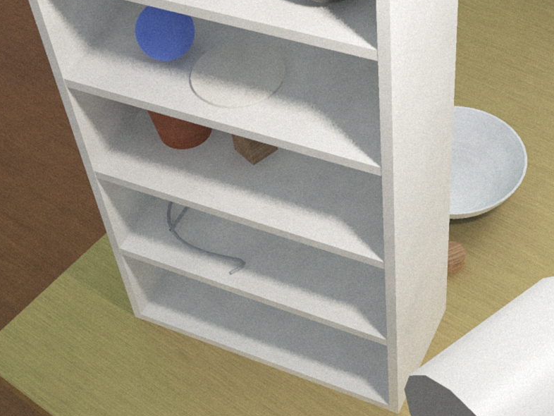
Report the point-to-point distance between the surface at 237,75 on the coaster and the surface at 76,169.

approximately 1.868 meters

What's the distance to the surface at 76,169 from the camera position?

approximately 2.801 meters

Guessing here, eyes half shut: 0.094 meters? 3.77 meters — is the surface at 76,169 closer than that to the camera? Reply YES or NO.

YES

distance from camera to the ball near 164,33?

approximately 0.986 meters

